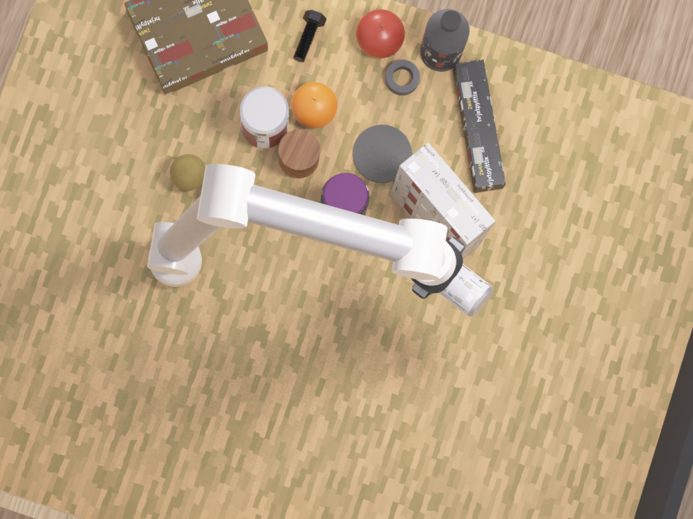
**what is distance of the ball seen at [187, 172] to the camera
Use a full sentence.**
The distance from the camera to the ball seen at [187, 172] is 286 centimeters.

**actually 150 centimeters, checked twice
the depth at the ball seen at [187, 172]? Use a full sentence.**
The ball seen at [187, 172] sits 150 centimeters from the camera.

